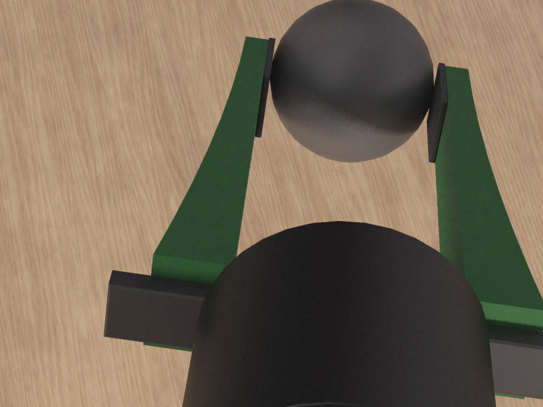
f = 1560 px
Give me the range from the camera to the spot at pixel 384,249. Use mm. 282
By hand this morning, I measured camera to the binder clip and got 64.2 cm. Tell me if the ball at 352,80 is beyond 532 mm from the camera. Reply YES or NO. NO
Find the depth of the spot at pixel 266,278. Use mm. 278
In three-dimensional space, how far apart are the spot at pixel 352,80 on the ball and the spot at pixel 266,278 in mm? 117
